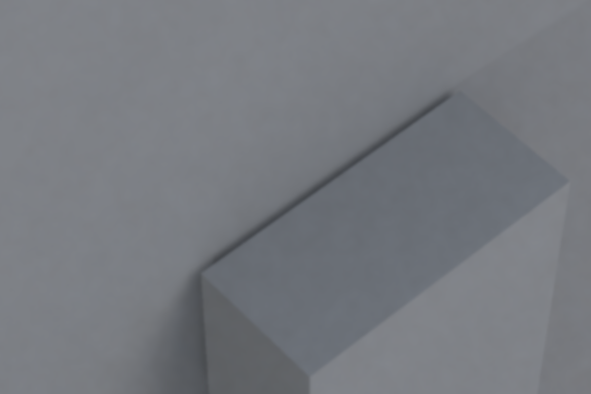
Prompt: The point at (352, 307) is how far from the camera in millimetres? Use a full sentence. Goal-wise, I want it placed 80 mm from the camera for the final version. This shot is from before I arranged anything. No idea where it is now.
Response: The camera sees the point at (352, 307) at a depth of 329 mm.

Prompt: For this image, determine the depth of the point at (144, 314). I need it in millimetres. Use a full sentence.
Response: The z-distance from the camera to the point at (144, 314) is 332 mm.

